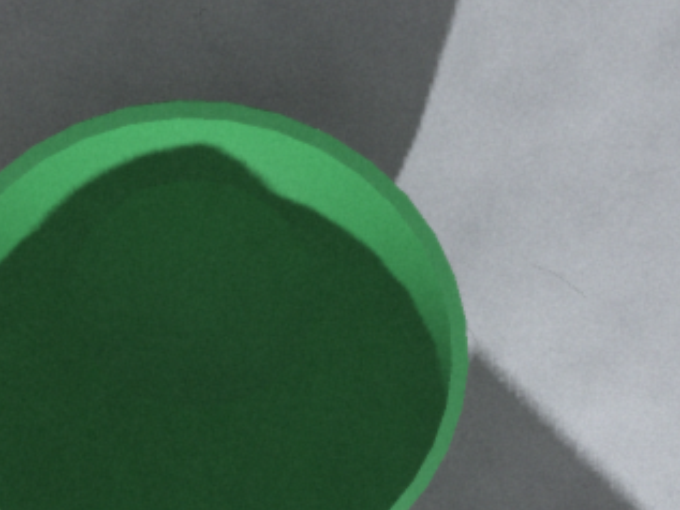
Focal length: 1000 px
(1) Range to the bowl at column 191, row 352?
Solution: ~22.7 centimetres
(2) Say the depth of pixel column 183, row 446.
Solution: ~22.7 centimetres
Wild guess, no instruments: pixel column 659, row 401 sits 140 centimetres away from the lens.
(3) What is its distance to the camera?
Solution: ~25 centimetres
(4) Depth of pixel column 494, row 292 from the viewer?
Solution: ~23.6 centimetres
